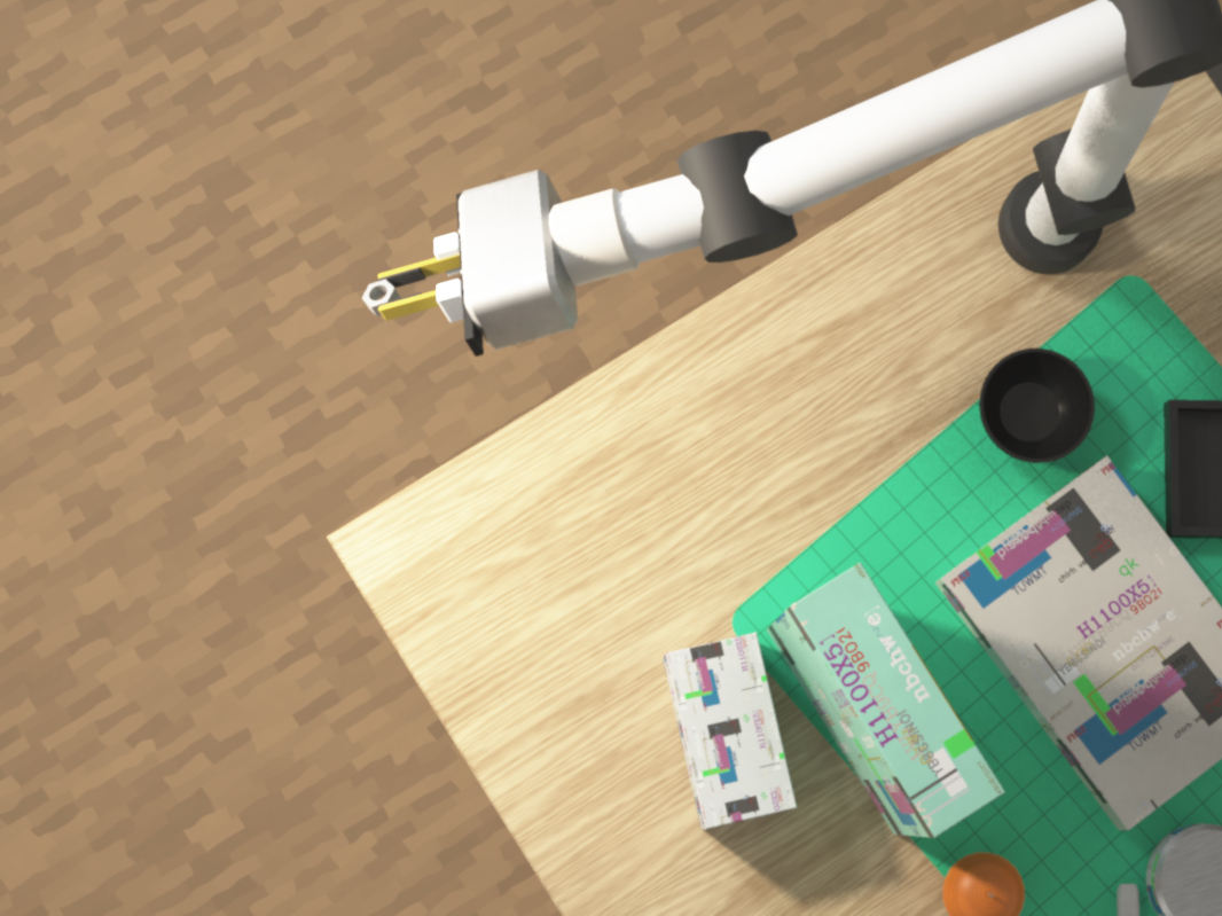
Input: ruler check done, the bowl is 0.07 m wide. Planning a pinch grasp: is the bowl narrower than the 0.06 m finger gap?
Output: no
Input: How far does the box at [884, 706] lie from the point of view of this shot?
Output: approximately 1.29 m
